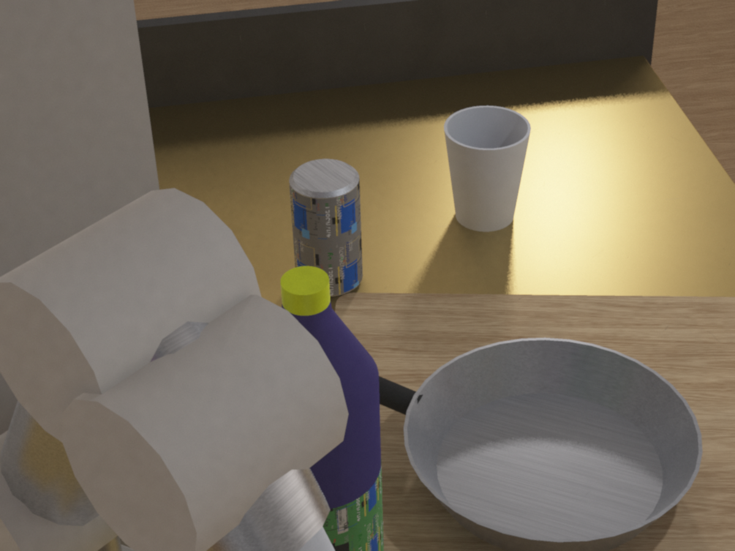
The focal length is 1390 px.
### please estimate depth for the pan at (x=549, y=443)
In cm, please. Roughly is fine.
118 centimeters

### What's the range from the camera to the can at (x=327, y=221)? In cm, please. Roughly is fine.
130 centimeters

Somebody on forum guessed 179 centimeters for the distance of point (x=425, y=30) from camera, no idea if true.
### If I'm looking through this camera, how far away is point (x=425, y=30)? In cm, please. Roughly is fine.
166 centimeters

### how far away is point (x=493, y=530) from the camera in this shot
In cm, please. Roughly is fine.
105 centimeters

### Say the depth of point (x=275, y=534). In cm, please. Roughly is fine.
71 centimeters

